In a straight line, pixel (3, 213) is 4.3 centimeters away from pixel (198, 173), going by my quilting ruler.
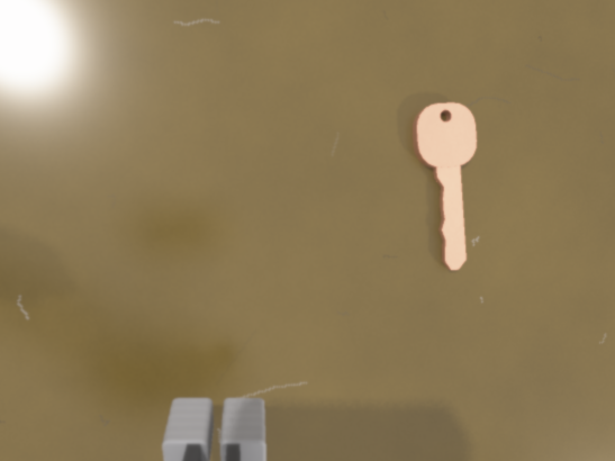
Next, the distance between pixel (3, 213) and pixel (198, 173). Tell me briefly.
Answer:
No need to estimate: it's 4.3 centimeters.
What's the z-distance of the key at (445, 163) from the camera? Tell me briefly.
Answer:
That's 11.9 centimeters.
